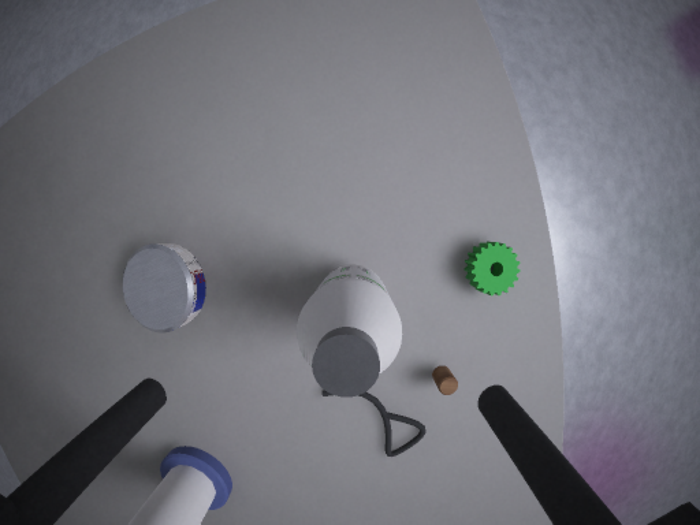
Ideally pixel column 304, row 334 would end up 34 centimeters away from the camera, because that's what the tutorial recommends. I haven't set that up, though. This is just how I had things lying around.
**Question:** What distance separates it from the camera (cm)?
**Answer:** 18.8 centimeters

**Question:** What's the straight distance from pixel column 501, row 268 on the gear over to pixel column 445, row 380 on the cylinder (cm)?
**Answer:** 11.3 centimeters

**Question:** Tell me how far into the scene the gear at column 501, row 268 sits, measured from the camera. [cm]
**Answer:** 29.5 centimeters

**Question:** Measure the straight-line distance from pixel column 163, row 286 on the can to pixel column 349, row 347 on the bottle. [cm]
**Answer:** 22.2 centimeters

